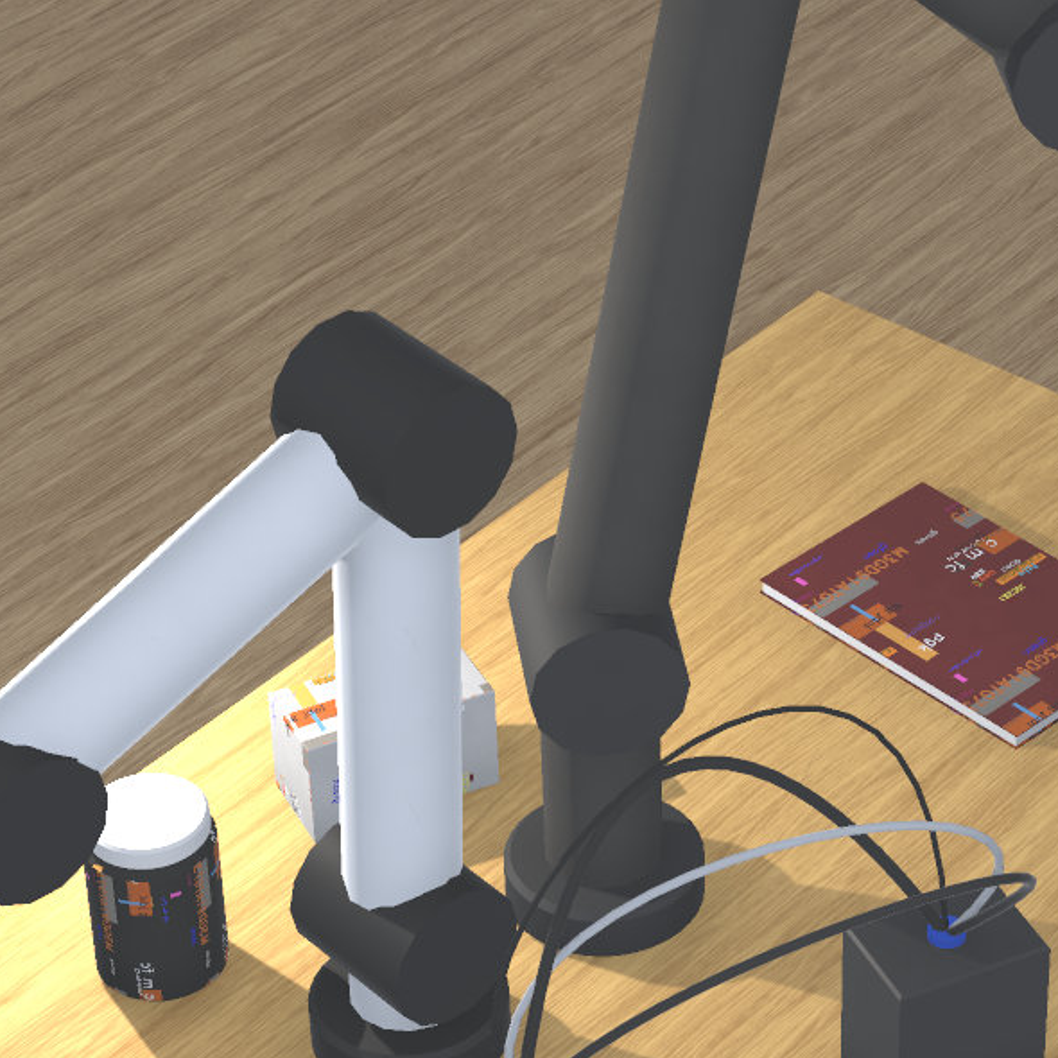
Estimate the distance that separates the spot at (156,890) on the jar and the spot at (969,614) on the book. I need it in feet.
2ft
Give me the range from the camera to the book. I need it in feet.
9ft
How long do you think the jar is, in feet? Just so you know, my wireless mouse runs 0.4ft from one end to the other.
0.4ft
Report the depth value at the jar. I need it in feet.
7.8ft
